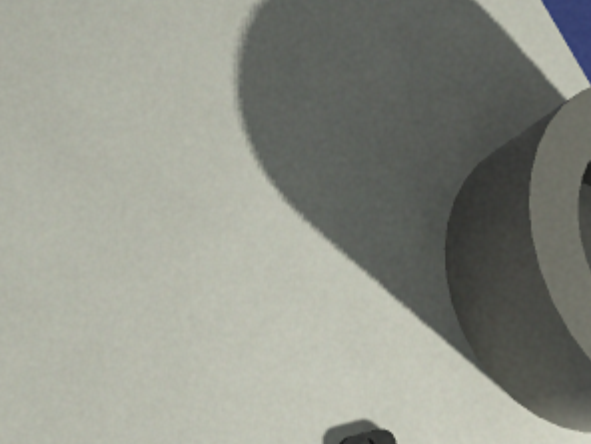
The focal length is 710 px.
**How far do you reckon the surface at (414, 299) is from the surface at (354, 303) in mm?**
21

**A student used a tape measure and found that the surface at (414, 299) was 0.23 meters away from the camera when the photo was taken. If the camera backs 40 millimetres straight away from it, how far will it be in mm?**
270

